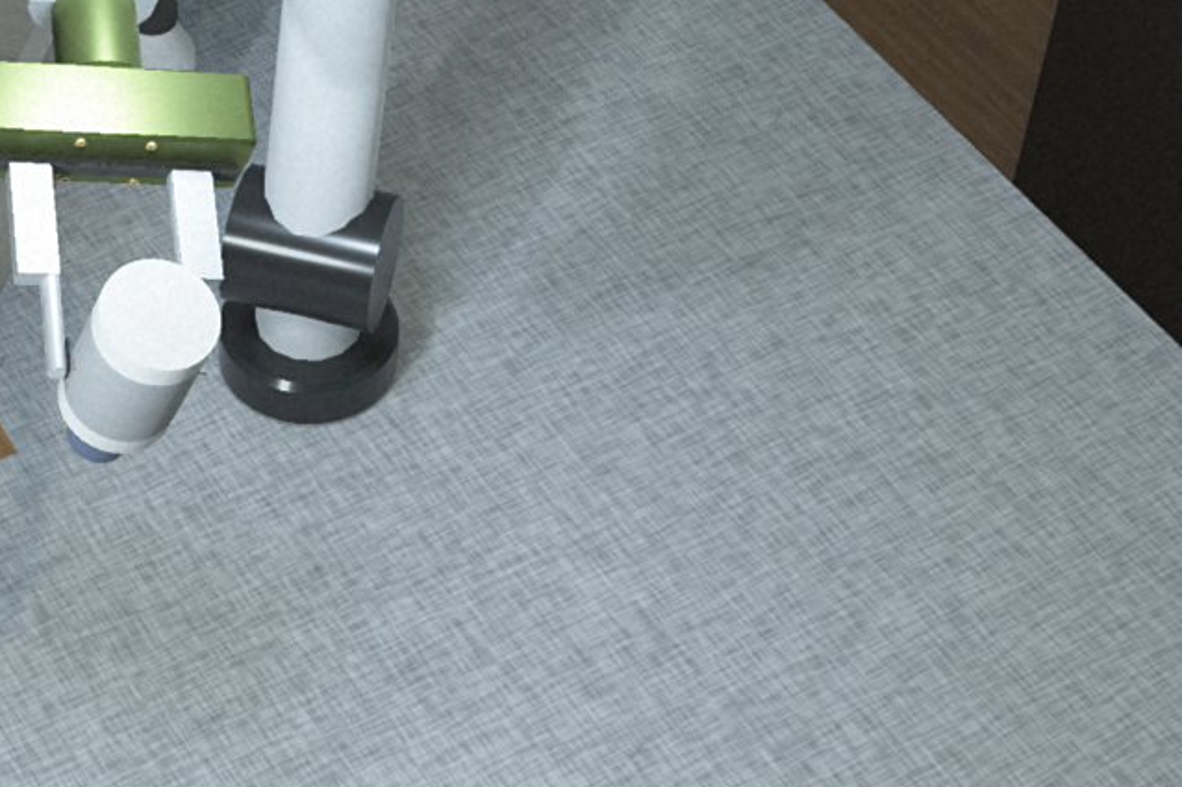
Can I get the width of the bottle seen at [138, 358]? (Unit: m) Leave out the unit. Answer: 0.05
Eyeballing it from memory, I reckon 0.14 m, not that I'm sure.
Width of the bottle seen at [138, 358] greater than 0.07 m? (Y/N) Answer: N
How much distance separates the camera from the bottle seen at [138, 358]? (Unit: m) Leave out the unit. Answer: 1.43
